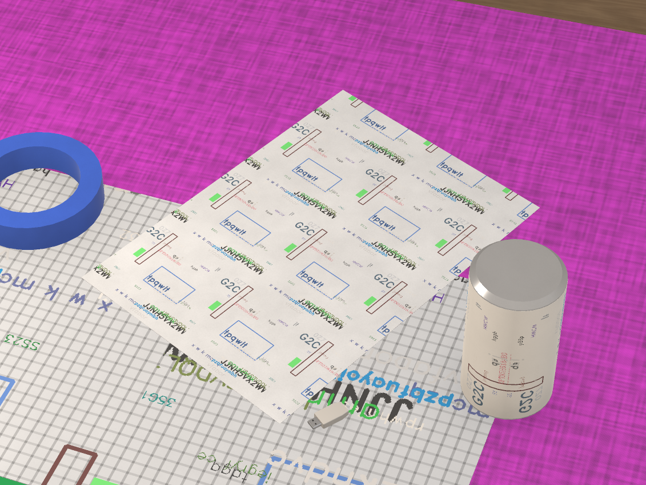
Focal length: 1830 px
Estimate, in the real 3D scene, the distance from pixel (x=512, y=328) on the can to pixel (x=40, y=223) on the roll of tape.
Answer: approx. 0.39 metres
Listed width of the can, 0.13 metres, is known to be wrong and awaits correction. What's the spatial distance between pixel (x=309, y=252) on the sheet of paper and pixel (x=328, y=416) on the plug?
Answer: approx. 0.17 metres
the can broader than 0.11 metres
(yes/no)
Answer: no
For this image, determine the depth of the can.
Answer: approx. 1.22 metres
